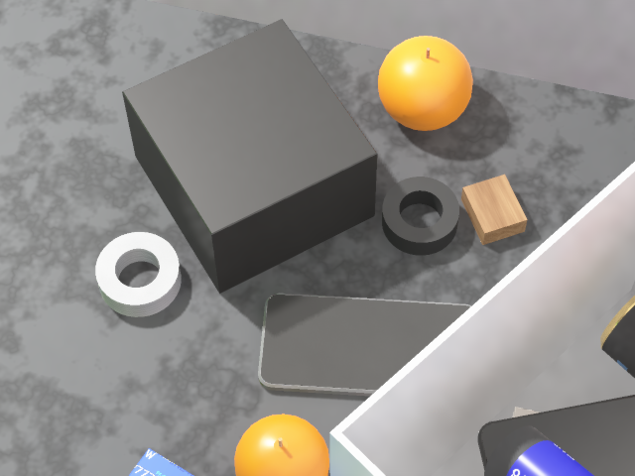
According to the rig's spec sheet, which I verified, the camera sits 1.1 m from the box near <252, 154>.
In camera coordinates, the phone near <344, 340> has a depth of 1.116 m.
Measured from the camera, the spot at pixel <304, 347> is 1.113 m away.
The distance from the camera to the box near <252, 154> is 1.1 m.
